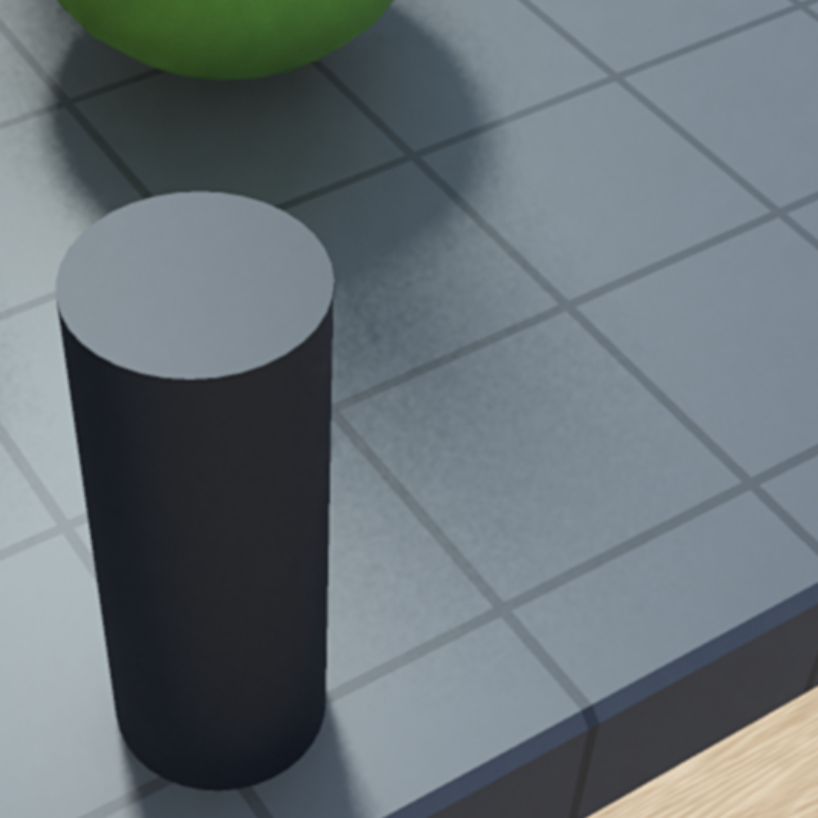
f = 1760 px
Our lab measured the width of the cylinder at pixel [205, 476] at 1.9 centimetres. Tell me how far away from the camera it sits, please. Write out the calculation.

Actual size = 1.9 cm (your figure)
Opposite edges: (84, 490), (329, 490)
Apparent size = 329 - 84 = 245 px
Depth = focal length · actual size / apparent size = 1760 · 1.9 / 245 = 13.6 cm
